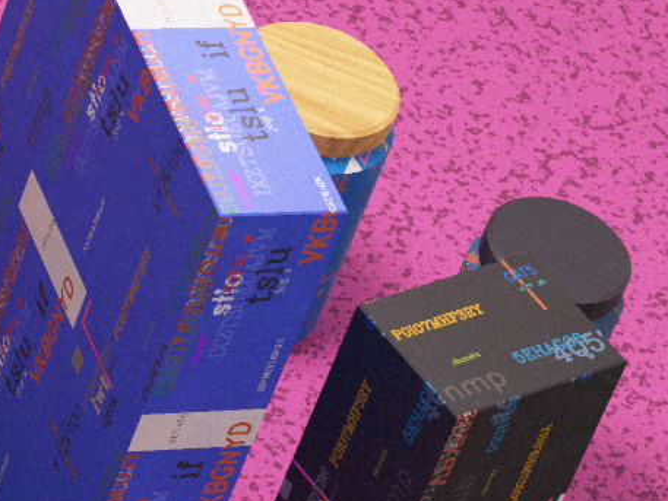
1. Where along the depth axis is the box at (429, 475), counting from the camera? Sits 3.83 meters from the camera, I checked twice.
3.83 meters
